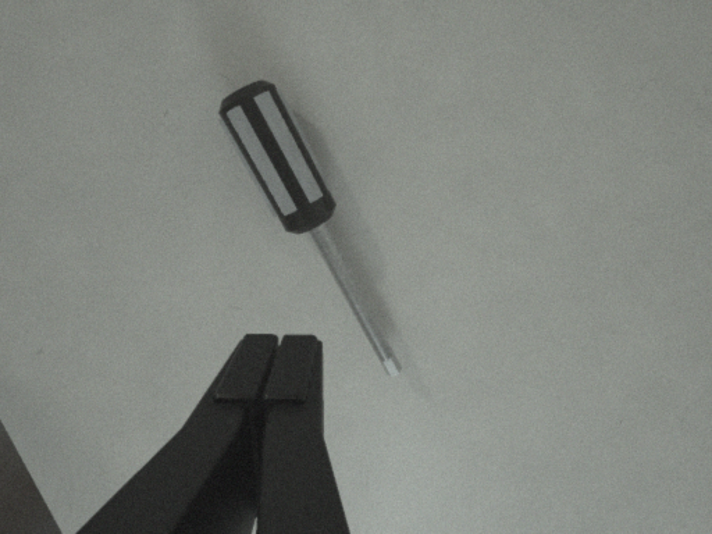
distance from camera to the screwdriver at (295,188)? 15.8 cm
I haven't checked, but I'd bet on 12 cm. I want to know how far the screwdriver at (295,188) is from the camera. 15.8 cm
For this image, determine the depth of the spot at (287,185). 15.7 cm
